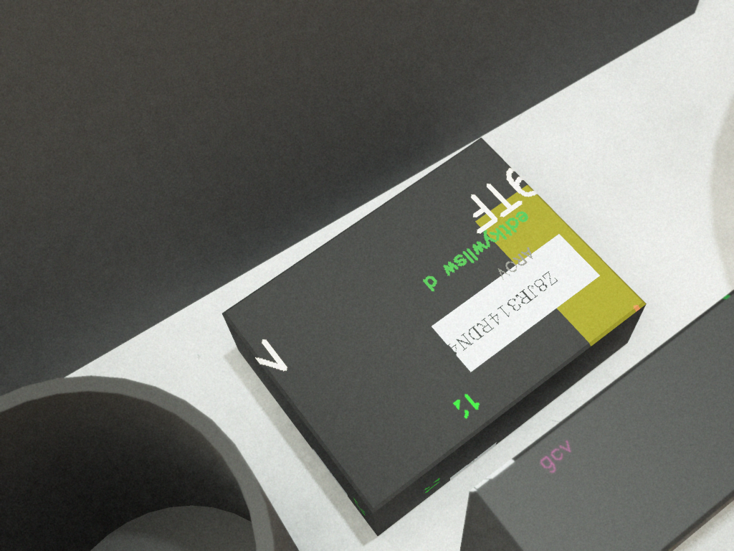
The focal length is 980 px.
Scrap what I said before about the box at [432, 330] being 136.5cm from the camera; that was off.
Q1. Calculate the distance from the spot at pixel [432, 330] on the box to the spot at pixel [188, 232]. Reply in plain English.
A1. Somewhere around 6.8cm.

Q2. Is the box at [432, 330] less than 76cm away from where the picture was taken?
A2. Yes.

